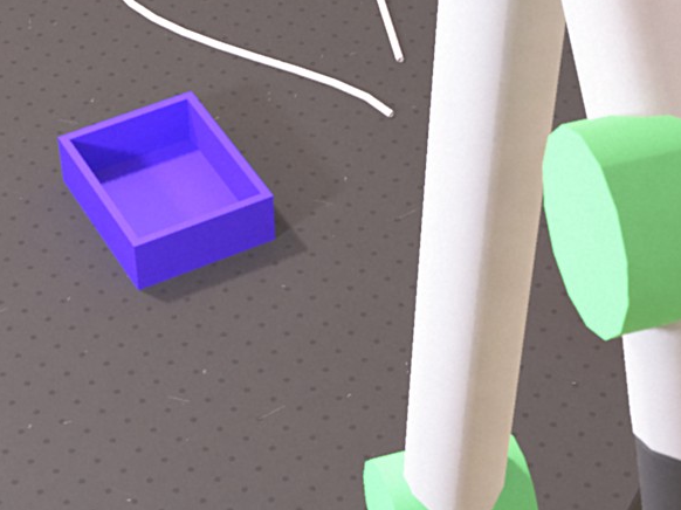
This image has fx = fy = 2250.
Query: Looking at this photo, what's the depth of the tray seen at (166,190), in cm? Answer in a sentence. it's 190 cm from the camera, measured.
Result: It's 190 cm, as stated.
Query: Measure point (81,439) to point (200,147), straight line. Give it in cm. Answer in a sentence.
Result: It comes to 34 cm.
